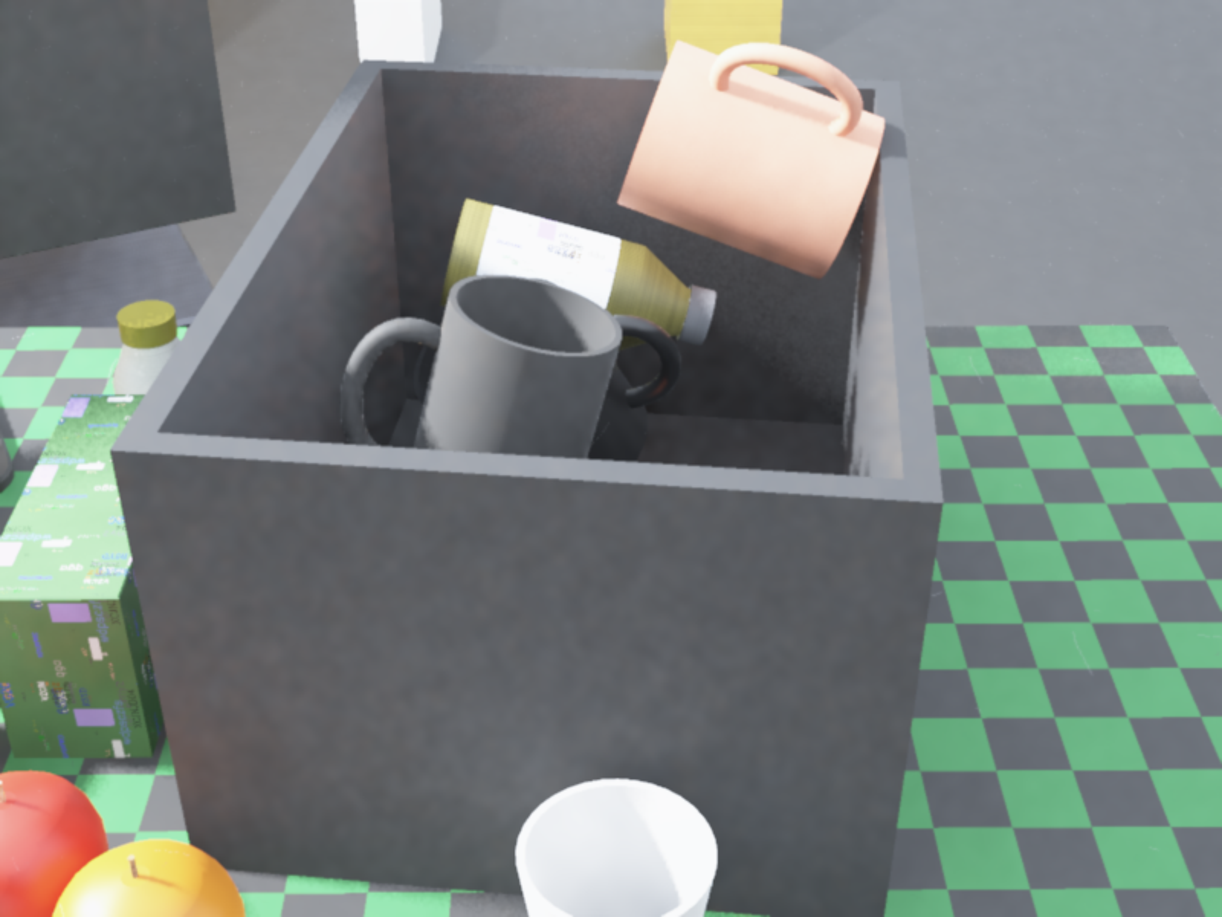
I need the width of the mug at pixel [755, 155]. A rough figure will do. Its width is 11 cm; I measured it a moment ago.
11 cm

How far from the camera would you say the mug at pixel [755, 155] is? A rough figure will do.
80 cm

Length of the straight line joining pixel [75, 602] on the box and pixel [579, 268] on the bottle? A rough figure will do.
29 cm

